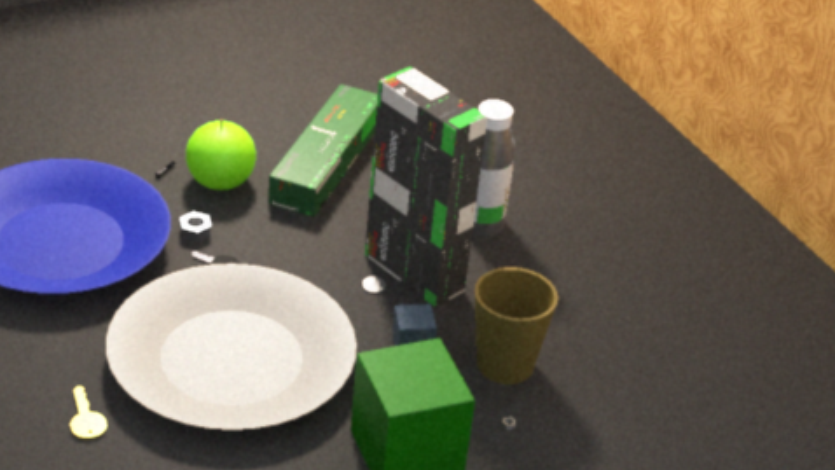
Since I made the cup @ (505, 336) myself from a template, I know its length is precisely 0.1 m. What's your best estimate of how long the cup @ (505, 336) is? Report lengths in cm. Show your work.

Actual size = 10.0 cm, as given
No estimate is needed, so the answer is 10.0 cm.
